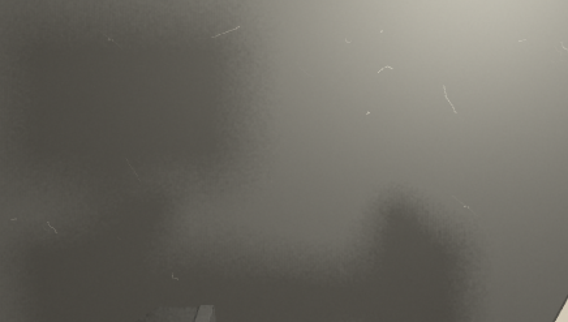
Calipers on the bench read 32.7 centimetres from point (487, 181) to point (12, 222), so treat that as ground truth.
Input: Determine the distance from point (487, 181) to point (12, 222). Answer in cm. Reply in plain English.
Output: Measured in 3D, the distance from point (487, 181) to point (12, 222) is 32.7 centimetres.
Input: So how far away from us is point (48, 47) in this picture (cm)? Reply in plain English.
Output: Seen from the camera, point (48, 47) lies at a depth of 52.2 centimetres.
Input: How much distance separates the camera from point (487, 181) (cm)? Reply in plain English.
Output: The camera depth at point (487, 181) is 49.3 centimetres.
